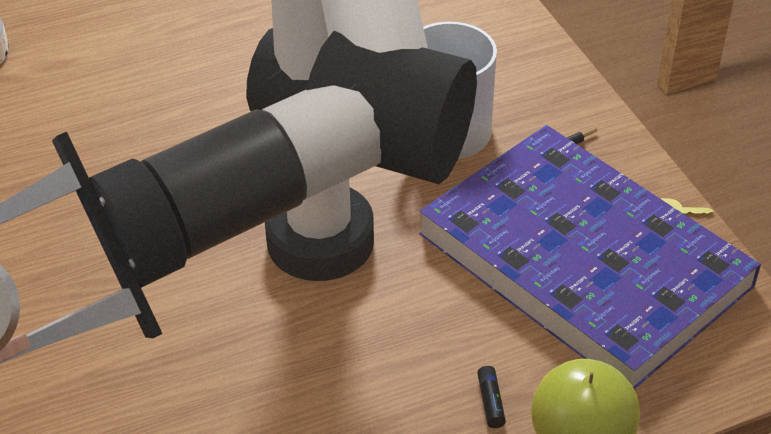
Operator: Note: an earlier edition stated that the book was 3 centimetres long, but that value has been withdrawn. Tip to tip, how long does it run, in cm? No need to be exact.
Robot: It's about 24 centimetres long.
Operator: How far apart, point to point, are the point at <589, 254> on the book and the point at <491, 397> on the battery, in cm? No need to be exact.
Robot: Around 16 centimetres.
